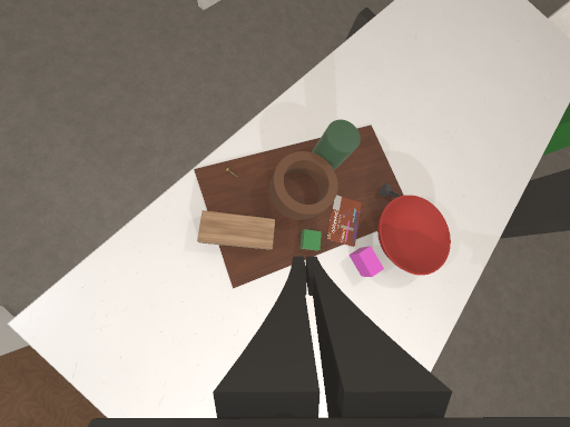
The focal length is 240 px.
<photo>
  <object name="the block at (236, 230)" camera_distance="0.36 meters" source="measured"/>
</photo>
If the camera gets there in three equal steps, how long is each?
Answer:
It works out to 0.12 meters.
